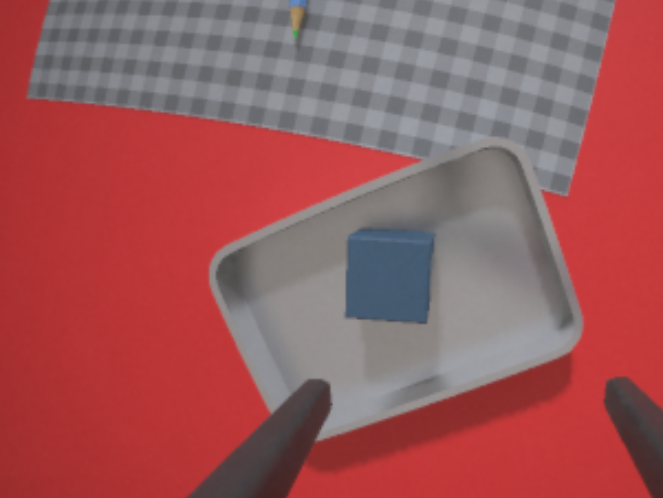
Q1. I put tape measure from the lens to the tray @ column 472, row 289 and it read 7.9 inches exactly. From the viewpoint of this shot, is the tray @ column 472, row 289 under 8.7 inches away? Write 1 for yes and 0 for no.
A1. 1

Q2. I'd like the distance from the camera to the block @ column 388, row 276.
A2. roughly 7 inches

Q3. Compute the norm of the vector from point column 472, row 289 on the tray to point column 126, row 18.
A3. roughly 8.1 inches

